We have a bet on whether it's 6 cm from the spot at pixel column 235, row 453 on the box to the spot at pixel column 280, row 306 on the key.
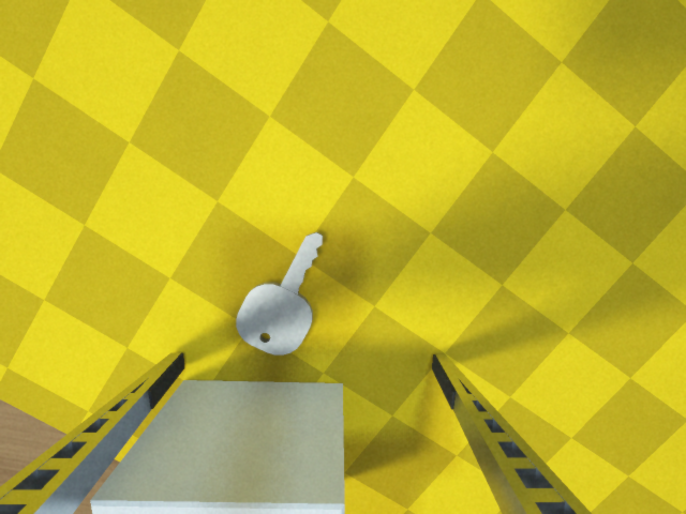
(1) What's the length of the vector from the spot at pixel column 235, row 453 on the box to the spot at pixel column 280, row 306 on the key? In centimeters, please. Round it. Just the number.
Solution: 5
